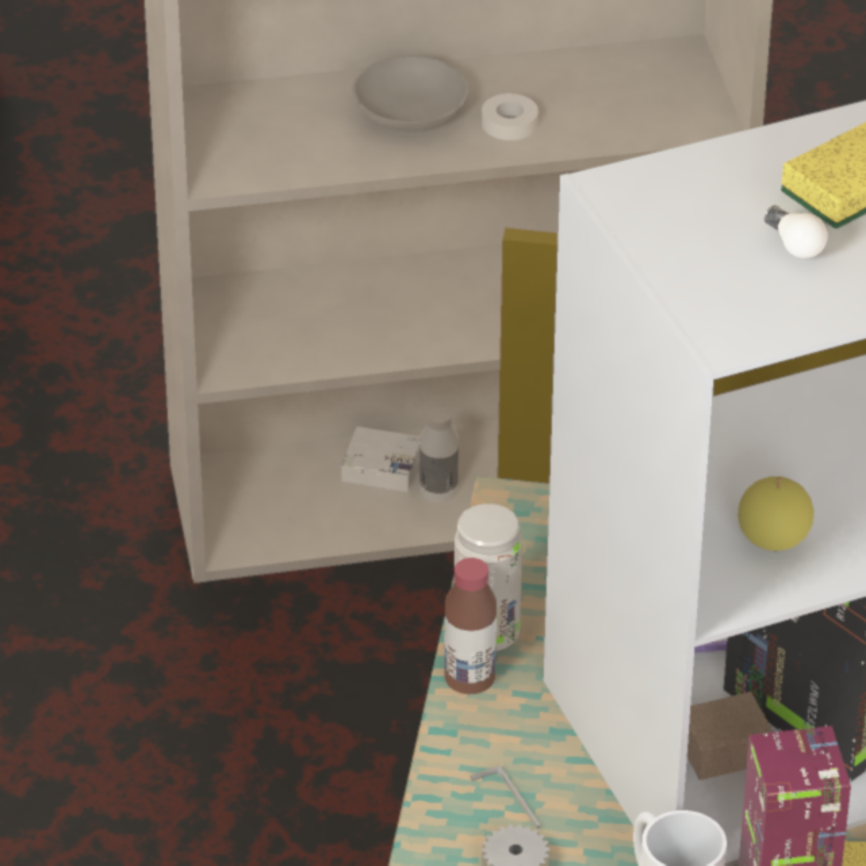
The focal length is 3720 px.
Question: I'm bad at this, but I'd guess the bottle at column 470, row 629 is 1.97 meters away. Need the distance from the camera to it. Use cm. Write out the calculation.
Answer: Real span ≈ 4.5 cm
Opposite edges: (445, 625), (495, 625)
Span in pixels = 495 - 445 = 50 px
Depth = focal length · real span / span in pixels = 3720 · 4.5 / 50 = 334.8 cm
